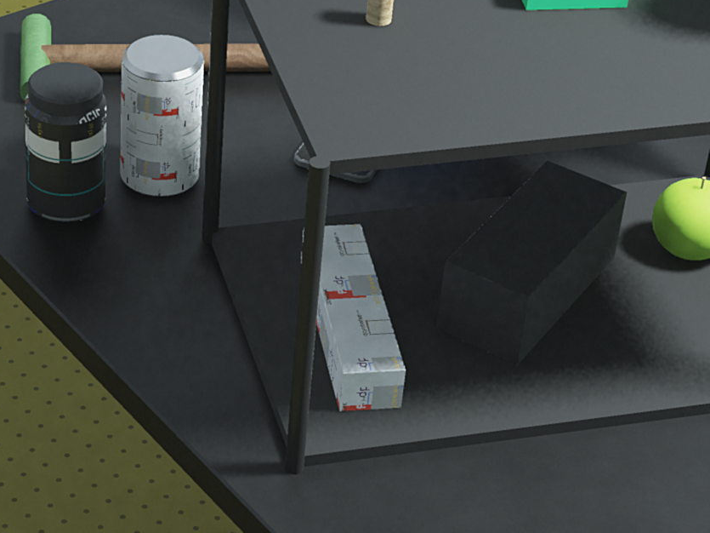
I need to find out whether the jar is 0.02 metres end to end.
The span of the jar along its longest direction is 0.13 metres.
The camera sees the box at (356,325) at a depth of 1.5 metres.
